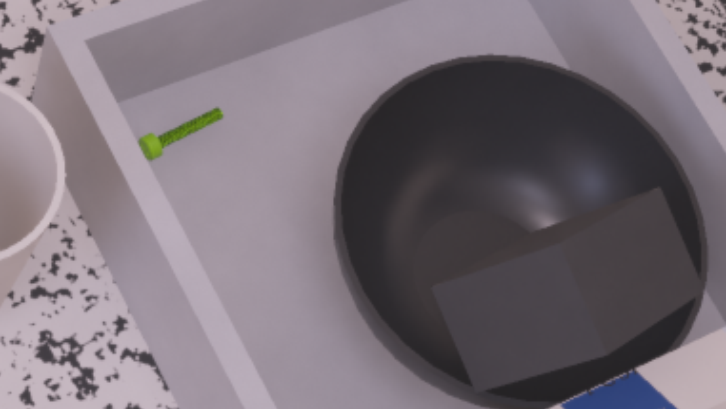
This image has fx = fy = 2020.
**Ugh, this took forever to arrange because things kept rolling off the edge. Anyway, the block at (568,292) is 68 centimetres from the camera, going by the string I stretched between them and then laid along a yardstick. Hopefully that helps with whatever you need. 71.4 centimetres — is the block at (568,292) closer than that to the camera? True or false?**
true

